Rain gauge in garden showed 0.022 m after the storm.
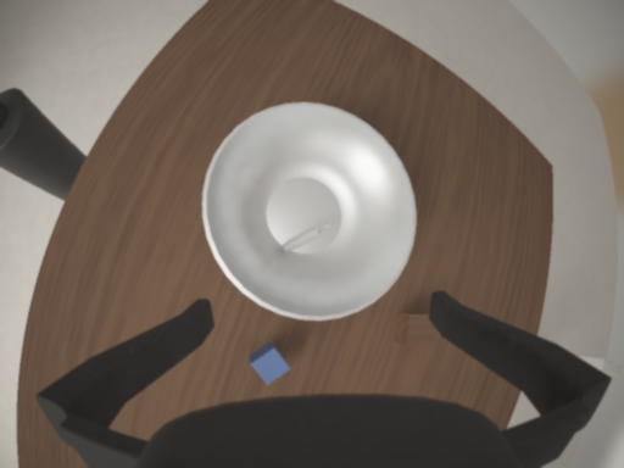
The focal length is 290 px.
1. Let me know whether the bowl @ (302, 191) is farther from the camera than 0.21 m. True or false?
True.
